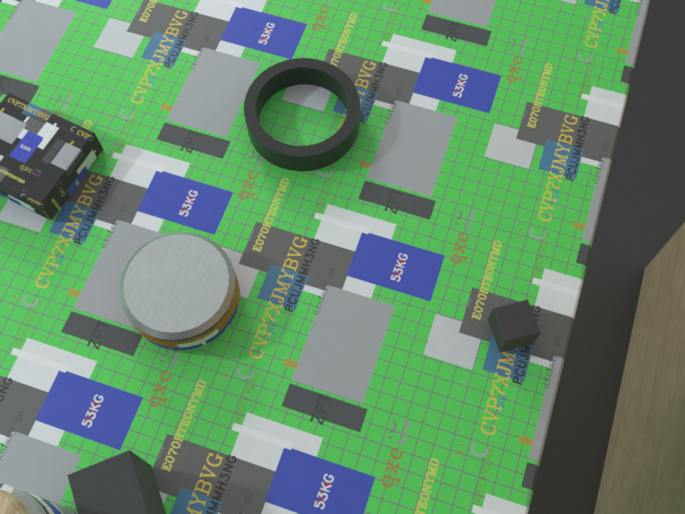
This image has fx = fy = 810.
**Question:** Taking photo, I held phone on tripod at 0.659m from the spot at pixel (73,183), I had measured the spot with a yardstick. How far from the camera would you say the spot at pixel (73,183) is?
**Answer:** 0.659m

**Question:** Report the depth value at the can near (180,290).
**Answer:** 0.592m

